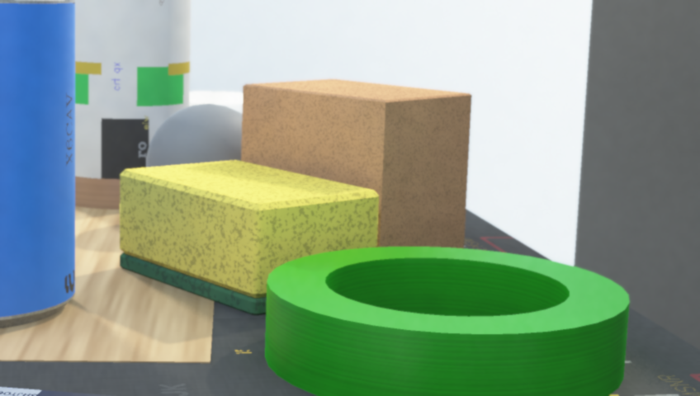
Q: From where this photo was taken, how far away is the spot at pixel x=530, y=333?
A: 35.4 cm
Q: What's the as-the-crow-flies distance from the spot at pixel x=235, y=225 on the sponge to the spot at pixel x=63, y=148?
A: 6.5 cm
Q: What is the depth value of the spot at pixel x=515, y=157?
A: 346.7 cm
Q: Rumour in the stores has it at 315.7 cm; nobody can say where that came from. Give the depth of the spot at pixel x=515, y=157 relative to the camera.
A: 346.7 cm
